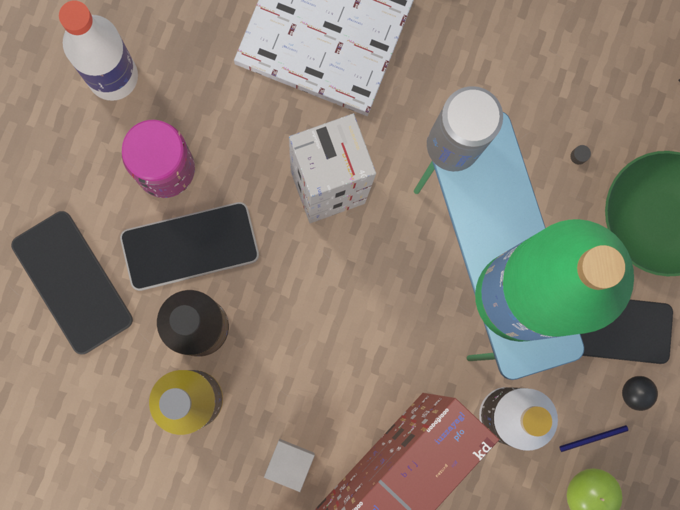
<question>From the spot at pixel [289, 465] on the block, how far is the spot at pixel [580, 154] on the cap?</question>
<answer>19 inches</answer>
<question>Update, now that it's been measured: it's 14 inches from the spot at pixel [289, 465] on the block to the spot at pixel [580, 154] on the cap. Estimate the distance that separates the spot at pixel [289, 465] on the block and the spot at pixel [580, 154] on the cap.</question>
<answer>14 inches</answer>
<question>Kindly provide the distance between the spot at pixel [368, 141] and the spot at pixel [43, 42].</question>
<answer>11 inches</answer>
